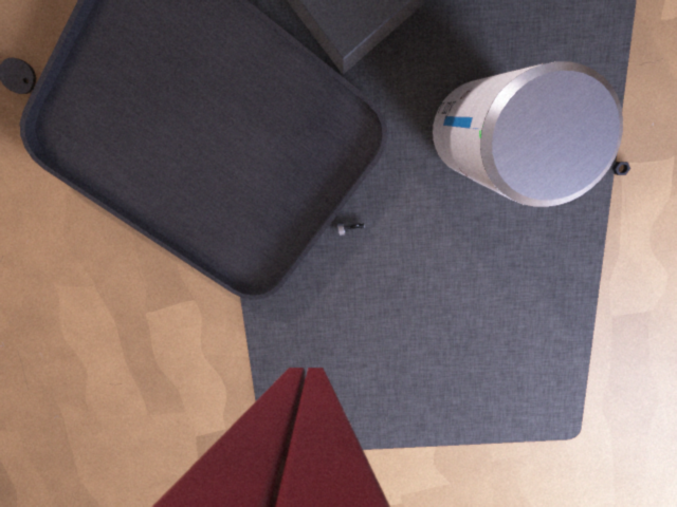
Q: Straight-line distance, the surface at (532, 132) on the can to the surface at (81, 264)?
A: ~13 in
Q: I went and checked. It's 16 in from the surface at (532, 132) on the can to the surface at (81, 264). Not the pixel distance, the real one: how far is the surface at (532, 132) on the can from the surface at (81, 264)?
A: 16 in
